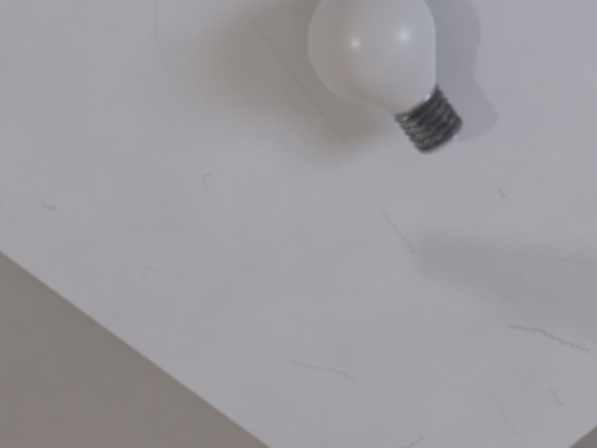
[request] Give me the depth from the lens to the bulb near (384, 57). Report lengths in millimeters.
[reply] 208 millimetres
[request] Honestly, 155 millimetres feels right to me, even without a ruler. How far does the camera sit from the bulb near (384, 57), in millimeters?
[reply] 208 millimetres
